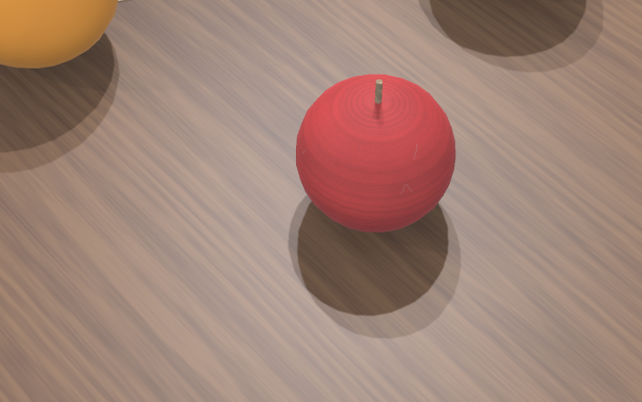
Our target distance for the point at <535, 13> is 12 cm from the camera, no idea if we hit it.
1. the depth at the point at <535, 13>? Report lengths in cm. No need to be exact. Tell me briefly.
The depth is 60 cm.
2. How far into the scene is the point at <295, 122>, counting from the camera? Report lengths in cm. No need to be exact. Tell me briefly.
55 cm, roughly.
